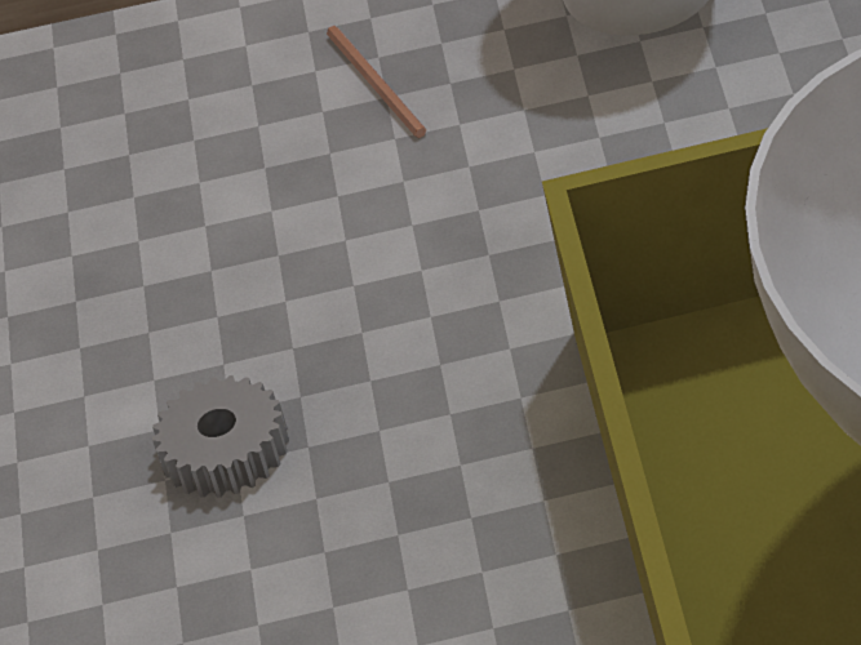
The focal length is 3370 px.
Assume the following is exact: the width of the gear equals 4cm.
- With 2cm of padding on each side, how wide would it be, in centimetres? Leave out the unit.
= 8
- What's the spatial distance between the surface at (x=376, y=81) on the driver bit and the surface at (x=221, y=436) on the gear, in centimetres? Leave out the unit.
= 18
